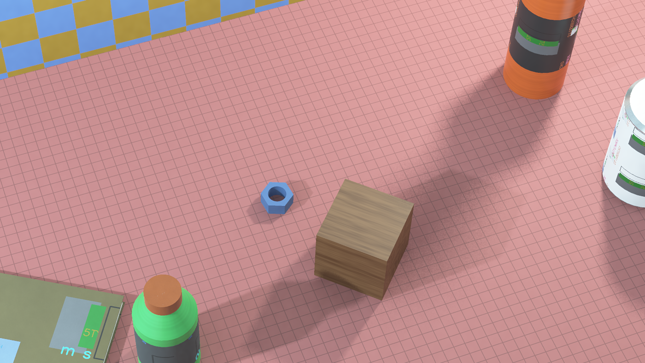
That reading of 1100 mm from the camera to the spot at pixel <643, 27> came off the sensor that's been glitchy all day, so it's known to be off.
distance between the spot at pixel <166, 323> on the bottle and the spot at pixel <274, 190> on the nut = 219 mm
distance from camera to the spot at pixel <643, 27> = 1477 mm
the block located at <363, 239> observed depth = 1244 mm
